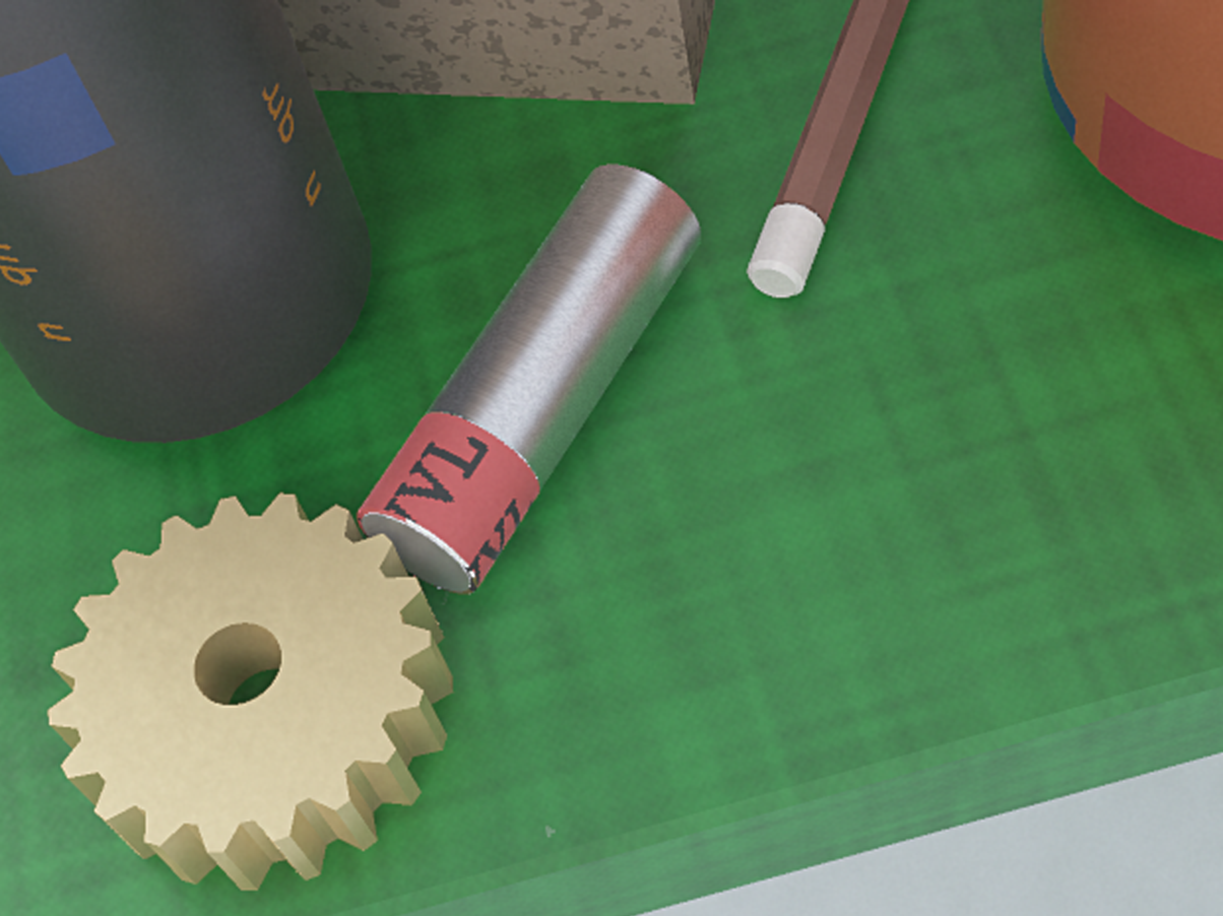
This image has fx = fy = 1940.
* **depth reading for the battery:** 11 inches
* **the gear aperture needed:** 2 inches
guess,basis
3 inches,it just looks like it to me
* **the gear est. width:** 2 inches
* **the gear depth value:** 11 inches
